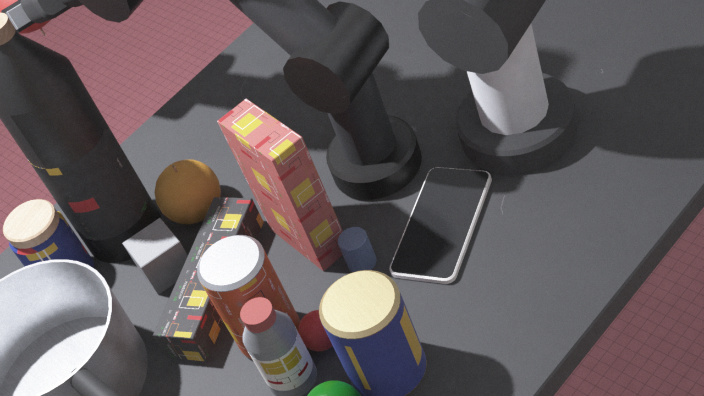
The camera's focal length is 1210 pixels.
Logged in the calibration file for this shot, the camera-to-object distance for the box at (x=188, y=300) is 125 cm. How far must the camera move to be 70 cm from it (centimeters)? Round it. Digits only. 55
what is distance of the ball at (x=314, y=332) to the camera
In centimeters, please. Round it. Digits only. 118
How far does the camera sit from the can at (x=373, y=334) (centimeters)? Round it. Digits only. 107
